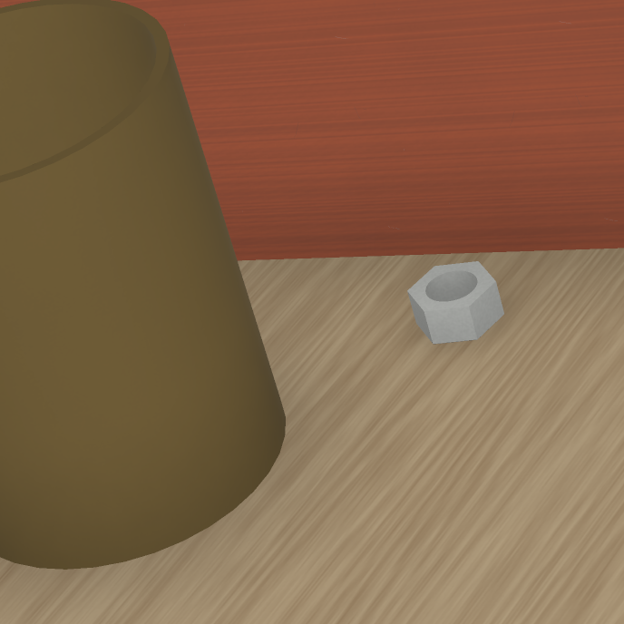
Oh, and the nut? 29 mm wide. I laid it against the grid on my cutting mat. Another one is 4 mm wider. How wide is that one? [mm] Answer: 33
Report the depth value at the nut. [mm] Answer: 990
